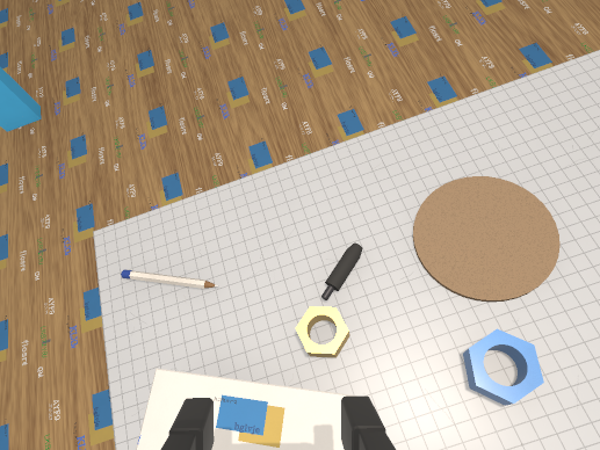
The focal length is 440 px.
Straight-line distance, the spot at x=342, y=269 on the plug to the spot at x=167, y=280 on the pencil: 139 mm.
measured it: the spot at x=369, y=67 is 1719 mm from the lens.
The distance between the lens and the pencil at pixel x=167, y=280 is 378 mm.
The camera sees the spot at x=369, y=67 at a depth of 1719 mm.
